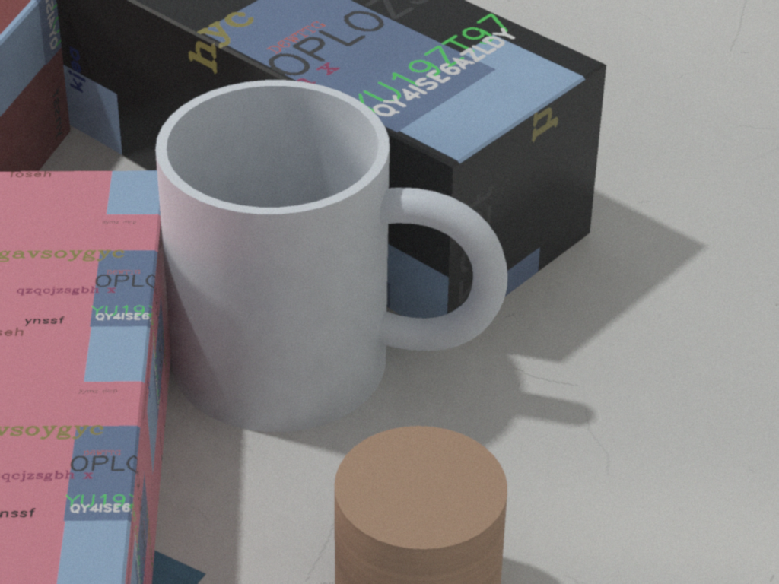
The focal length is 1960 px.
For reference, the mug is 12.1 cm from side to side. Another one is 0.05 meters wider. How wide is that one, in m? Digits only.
0.171
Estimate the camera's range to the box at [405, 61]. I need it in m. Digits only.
0.77
